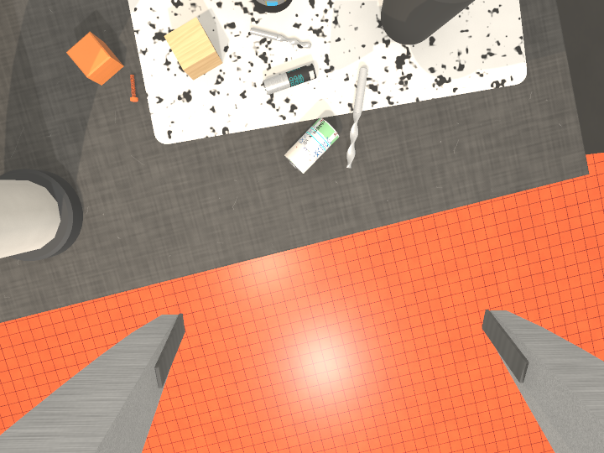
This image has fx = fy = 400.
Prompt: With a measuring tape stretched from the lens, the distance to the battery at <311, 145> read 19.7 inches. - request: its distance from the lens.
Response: 19.7 inches

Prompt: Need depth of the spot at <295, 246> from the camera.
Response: 21.5 inches

